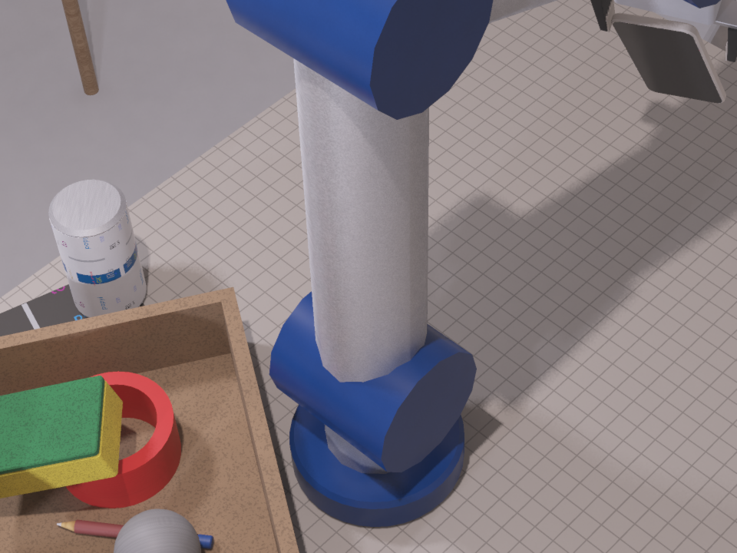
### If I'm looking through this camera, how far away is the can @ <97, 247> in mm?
approx. 1293 mm

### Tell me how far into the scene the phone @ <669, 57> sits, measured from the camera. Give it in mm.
approx. 1310 mm

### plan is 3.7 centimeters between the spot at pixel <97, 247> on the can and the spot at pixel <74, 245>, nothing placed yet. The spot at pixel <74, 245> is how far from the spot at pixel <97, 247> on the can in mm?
approx. 19 mm

